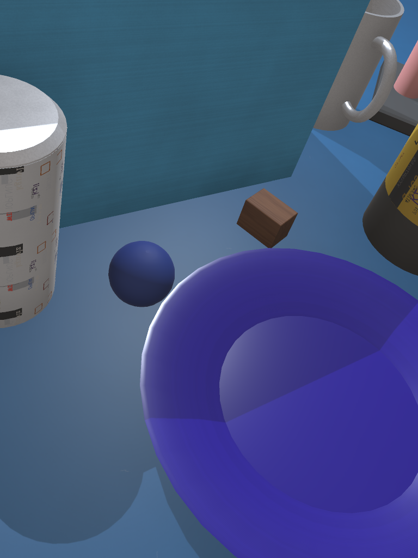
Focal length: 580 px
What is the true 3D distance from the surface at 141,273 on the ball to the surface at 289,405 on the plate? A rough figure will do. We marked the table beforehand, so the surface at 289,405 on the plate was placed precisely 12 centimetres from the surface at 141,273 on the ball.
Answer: 12 centimetres
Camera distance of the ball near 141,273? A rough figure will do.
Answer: 35 centimetres
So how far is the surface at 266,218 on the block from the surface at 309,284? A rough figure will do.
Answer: 6 centimetres
